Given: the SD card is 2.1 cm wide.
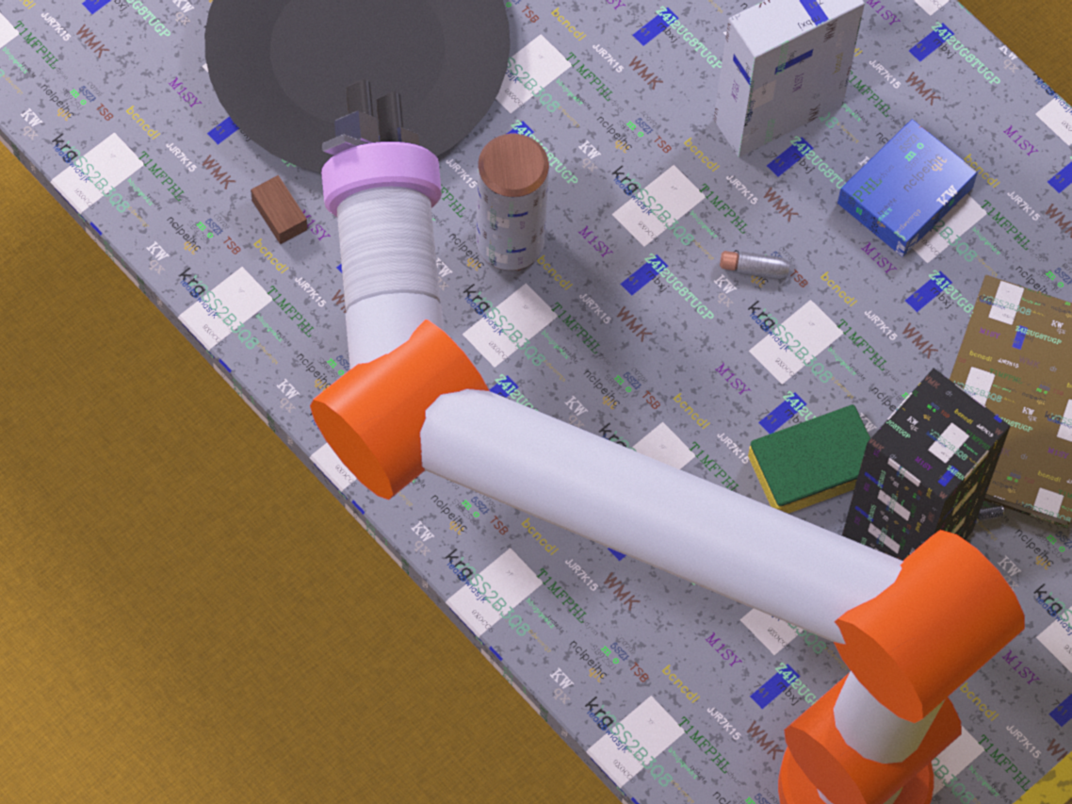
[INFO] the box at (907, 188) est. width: 9 cm.
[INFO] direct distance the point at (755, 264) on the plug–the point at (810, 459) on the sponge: 17 cm.
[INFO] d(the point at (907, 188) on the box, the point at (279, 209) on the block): 49 cm.
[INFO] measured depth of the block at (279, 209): 289 cm.
